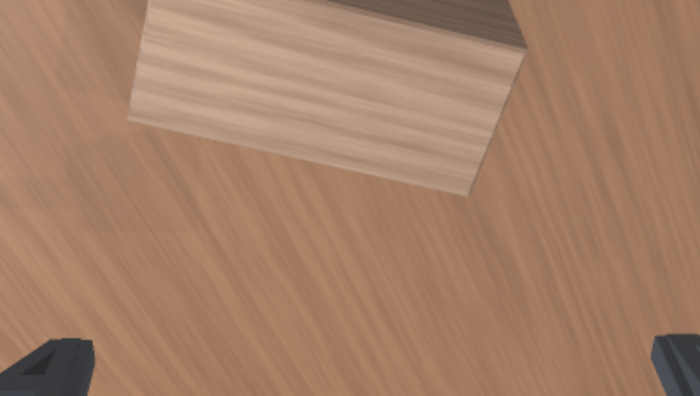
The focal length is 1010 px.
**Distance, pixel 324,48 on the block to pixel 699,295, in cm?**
18.8 cm

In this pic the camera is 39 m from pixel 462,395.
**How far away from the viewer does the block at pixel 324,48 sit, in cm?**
25.1 cm

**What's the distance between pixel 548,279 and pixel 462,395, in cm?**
6.1 cm

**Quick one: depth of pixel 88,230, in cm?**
34.5 cm

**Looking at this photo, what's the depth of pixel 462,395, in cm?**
About 39 cm, going by the photo. Is 39 m a typo?

